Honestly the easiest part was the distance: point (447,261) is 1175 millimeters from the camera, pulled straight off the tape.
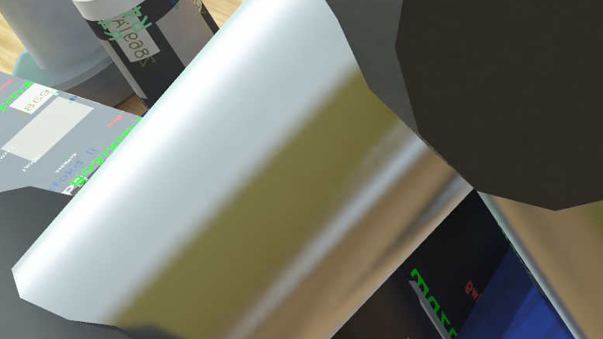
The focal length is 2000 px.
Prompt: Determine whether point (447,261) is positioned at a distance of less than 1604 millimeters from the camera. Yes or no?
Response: Yes.

